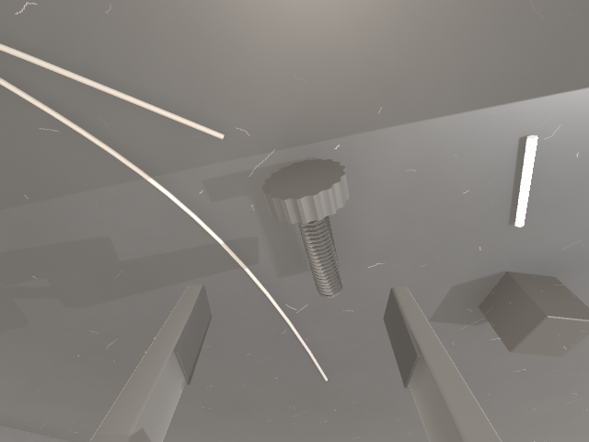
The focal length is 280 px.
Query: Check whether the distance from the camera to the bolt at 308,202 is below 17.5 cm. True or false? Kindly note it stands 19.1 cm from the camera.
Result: false
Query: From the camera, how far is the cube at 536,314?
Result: It's 27.7 cm away.
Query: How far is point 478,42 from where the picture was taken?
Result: That's 19.4 cm.
